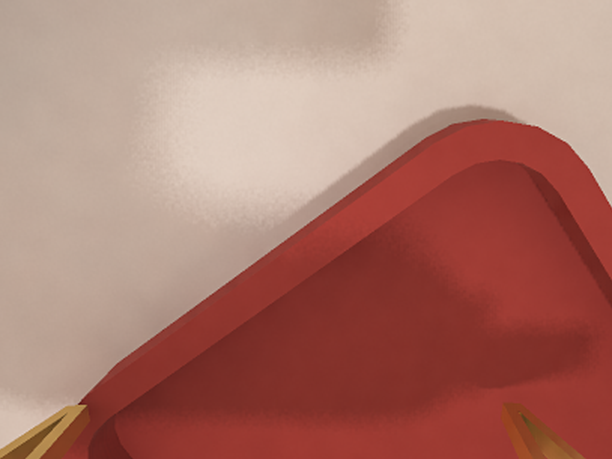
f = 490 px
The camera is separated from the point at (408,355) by 11.7 cm.
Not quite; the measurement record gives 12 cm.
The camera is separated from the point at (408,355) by 12 cm.
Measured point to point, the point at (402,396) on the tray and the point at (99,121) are 9.8 cm apart.
